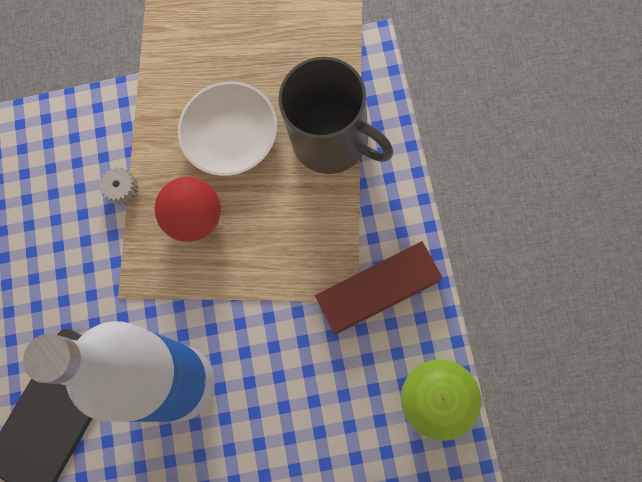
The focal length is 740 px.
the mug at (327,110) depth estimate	79.8 cm
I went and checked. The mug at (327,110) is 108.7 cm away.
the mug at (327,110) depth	108.7 cm
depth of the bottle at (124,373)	72.3 cm
